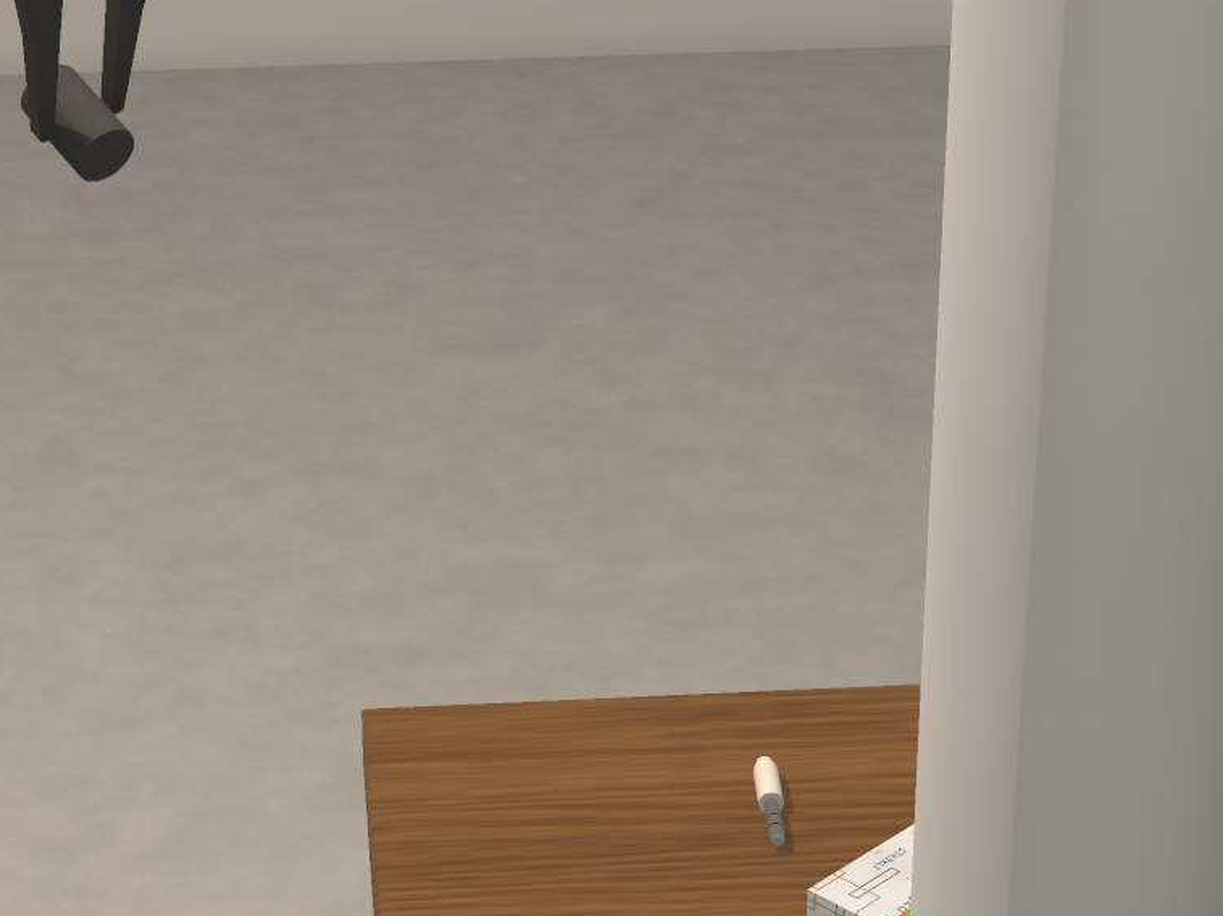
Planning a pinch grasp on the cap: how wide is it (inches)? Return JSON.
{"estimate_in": 0.8}
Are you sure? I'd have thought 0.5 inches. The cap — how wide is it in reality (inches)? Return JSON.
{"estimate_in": 0.8}
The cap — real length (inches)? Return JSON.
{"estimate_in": 1.1}
